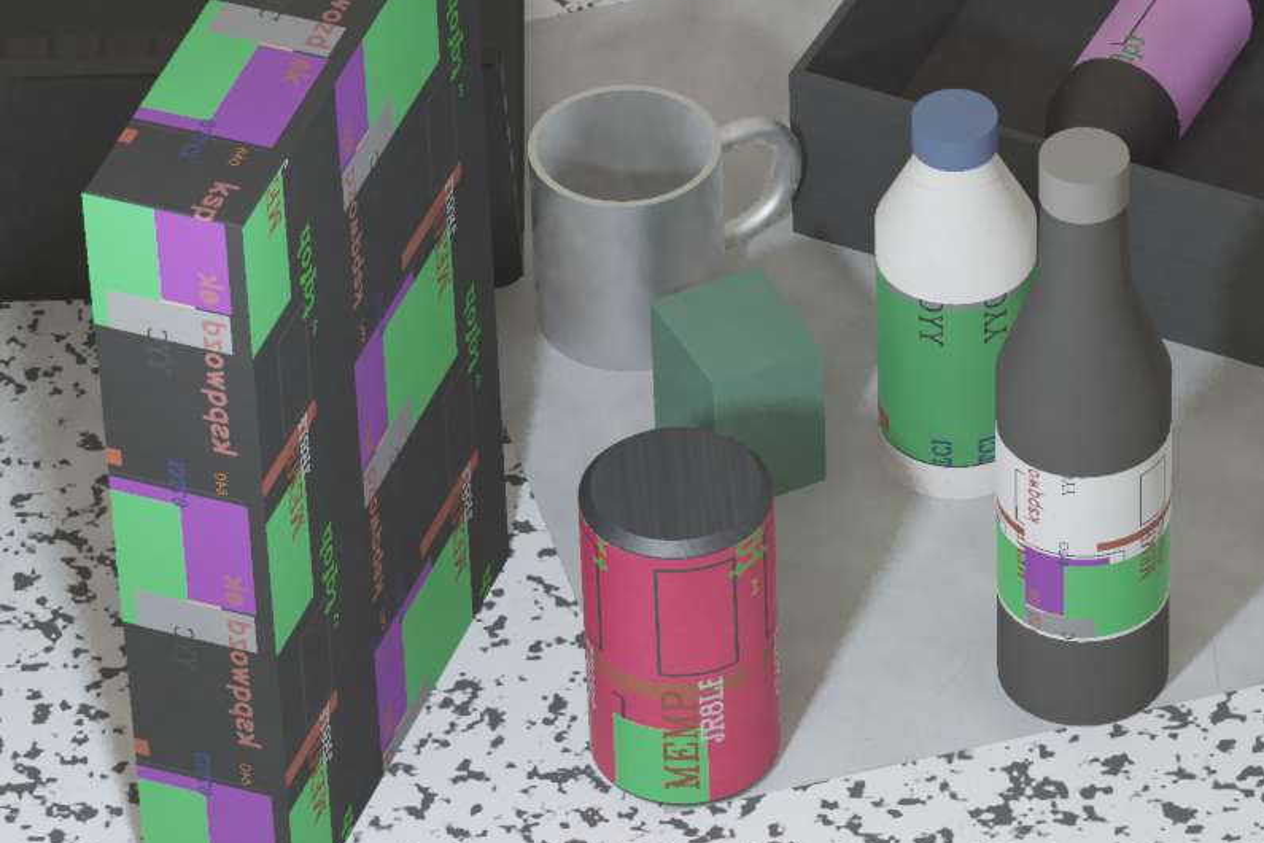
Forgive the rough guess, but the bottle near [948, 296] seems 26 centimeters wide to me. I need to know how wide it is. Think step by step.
Depth ≈ 305.2 cm
Opposite edges: (876, 294), (1026, 294)
Size in pixels = 1026 − 876 = 150 px
Focal length ≈ 8690 px
Real size = depth × size in pixels / focal length = 305.2 × 150 / 8690 = 5.3 cm
